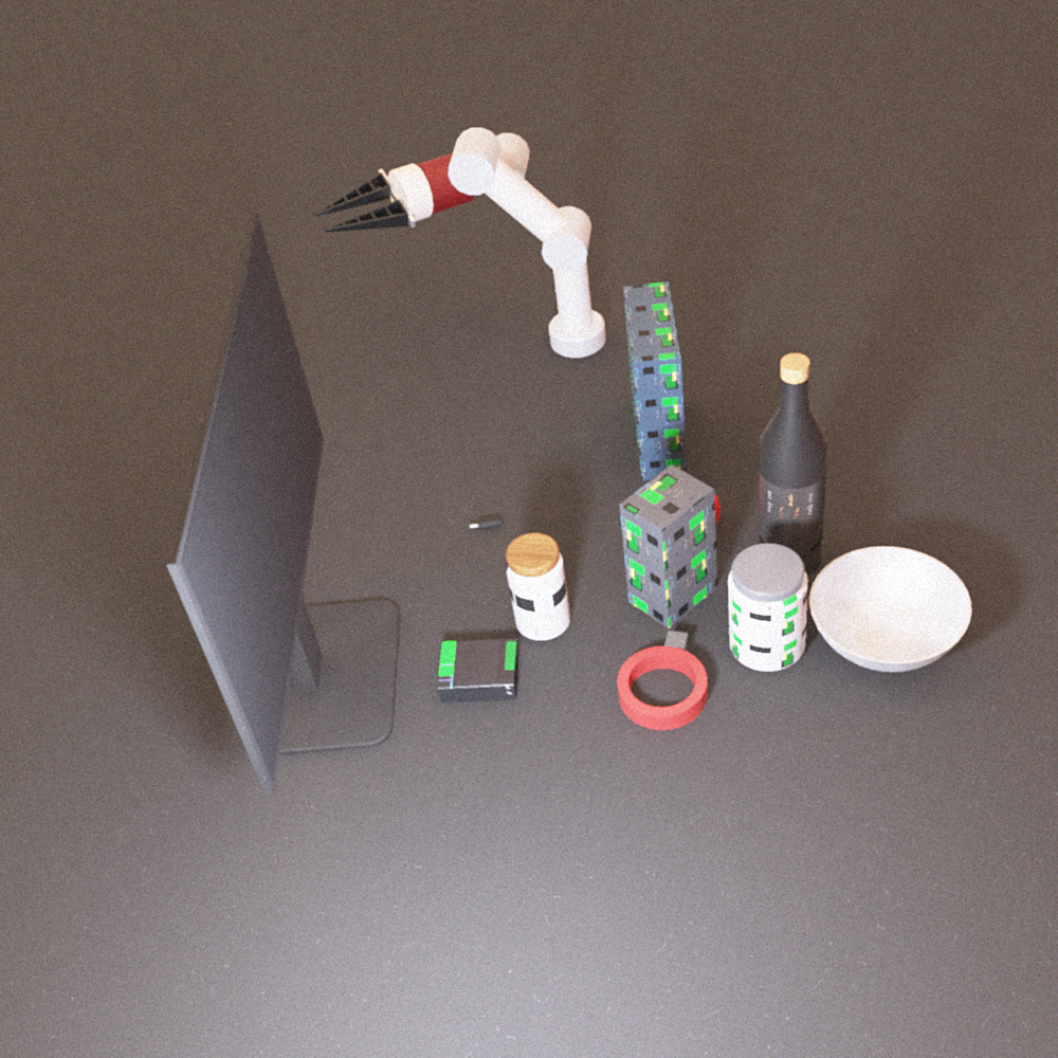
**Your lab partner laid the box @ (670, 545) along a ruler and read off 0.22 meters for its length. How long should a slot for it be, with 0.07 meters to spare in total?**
Going by the figure you gave, it's 0.29 meters.

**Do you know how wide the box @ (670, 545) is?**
0.13 meters wide.

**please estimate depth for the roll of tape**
1.78 meters.

